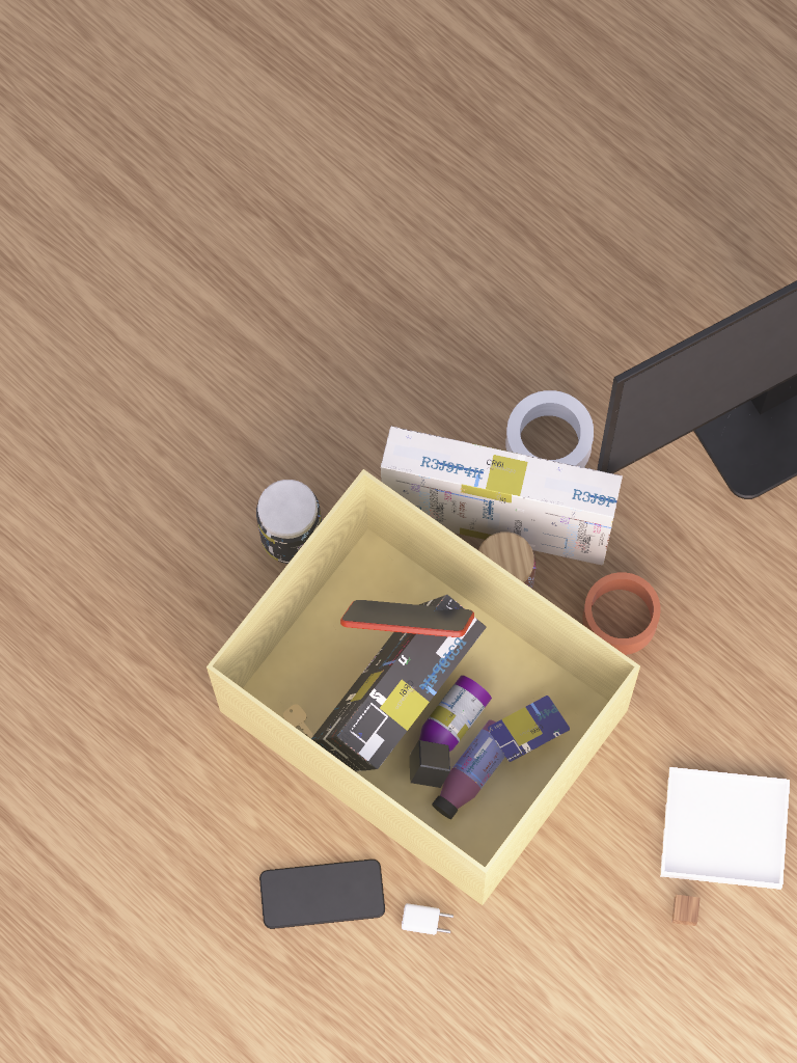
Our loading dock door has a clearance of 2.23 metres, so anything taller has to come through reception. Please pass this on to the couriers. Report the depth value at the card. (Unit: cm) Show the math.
Physical span: about 5.1 cm
Opposite edges: (518, 710), (538, 745)
Span in the image = sqrt((538 - 518)^2 + (745 - 710)^2) = 40 px
Focal length: about 2740 px
Distance from the camera = focal length * physical span / span in the image = 2740 * 5.1 / 40 = 349.3 cm
